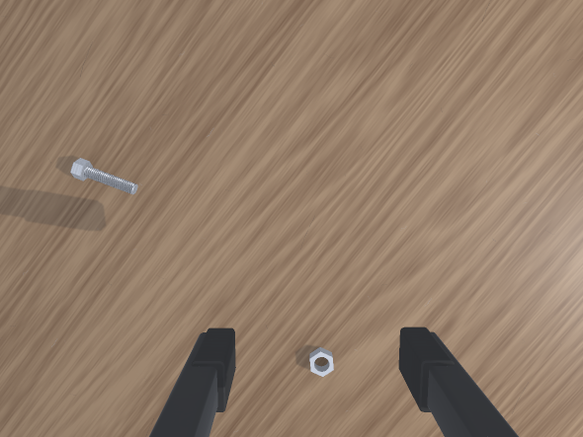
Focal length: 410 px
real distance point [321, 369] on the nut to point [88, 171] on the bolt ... 212 mm.
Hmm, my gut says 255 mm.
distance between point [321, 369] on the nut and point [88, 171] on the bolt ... 212 mm.
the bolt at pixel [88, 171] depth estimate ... 280 mm.
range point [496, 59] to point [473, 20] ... 30 mm.
